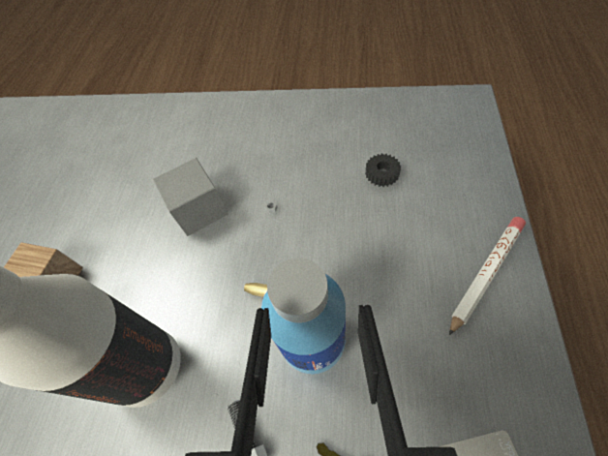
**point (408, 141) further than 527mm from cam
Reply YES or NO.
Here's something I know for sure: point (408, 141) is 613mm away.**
YES

